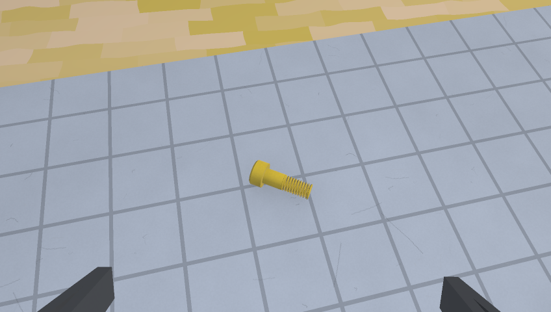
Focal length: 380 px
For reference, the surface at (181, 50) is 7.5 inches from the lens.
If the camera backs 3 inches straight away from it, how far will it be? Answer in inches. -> That would be 10.5 inches.
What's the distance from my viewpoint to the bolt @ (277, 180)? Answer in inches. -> Depth: 5.7 inches.
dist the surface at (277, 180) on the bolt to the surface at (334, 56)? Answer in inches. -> 3.1 inches
